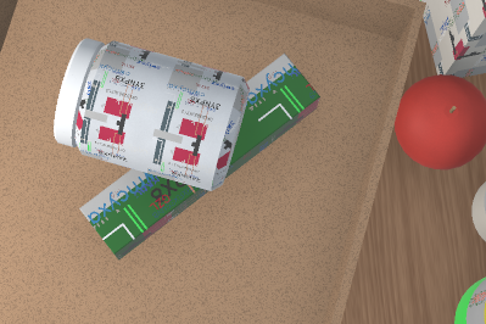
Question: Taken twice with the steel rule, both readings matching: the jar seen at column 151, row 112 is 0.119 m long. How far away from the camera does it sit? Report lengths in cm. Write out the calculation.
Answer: Physical size = 11.9 cm (from the question)
Opposite edges: (61, 86), (236, 136)
Size in the image = √((236 − 61)² + (136 − 86)²) = 182 px
Focal length ≈ 1140 px
Distance = focal length × physical size ÷ size in the image = 1140 × 11.9 ÷ 182 = 74.5 cm
